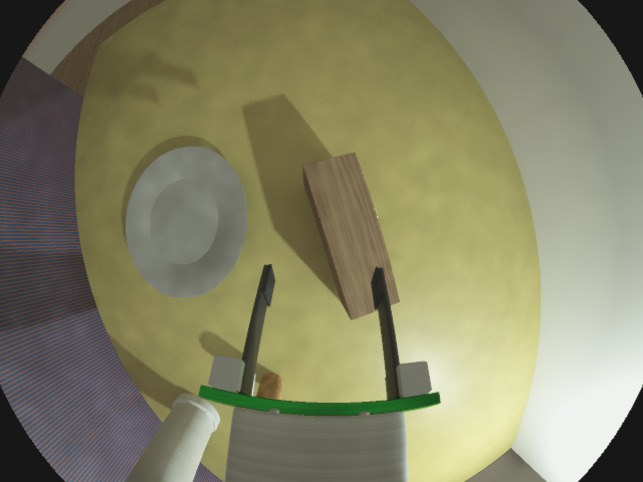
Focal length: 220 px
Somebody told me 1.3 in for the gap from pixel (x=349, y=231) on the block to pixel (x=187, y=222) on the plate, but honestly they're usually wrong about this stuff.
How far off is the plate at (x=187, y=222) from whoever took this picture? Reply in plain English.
Measured from the camera, the plate at (x=187, y=222) is 10.3 in away.
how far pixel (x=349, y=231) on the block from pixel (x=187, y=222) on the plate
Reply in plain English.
The distance from pixel (x=349, y=231) on the block to pixel (x=187, y=222) on the plate is 8.6 in.
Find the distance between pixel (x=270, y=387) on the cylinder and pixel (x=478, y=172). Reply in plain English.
A string stretched from pixel (x=270, y=387) on the cylinder to pixel (x=478, y=172) would measure 18.4 in.
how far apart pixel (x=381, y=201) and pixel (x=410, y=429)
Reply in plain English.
Straight-line distance, pixel (x=381, y=201) to pixel (x=410, y=429): 17.5 in.
